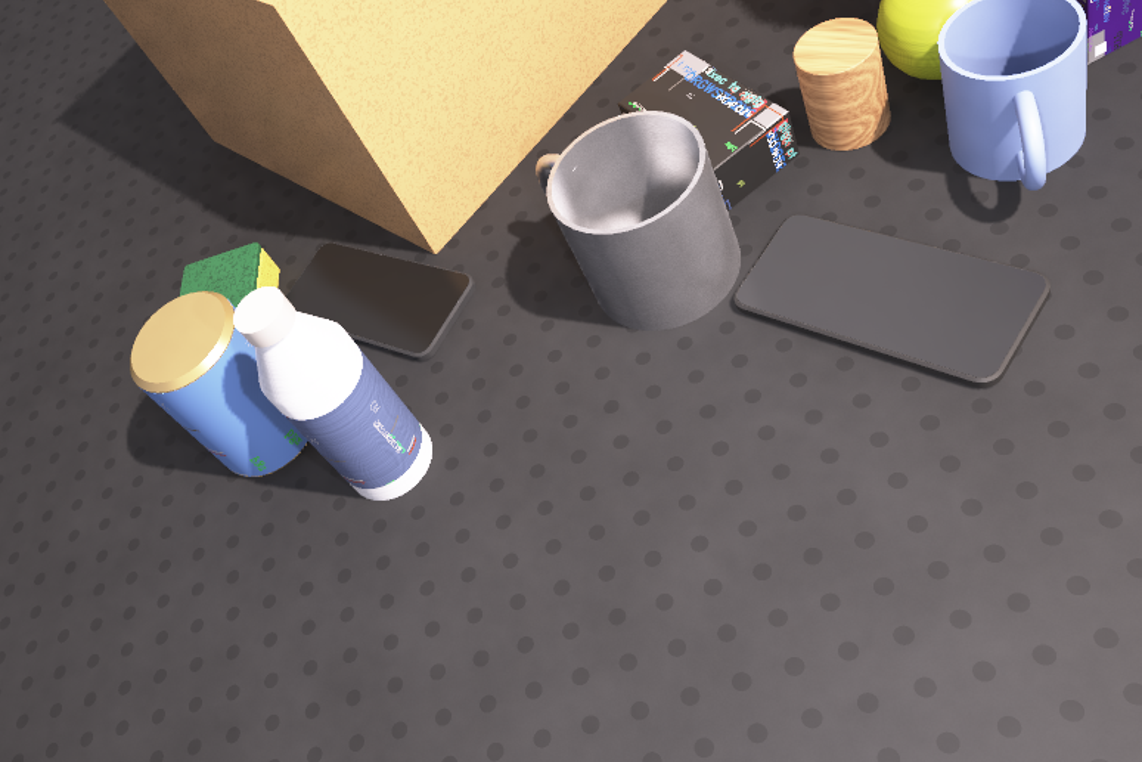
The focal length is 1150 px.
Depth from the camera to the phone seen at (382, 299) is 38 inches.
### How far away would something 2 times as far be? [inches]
76 inches

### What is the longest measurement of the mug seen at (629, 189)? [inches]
approximately 6.2 inches

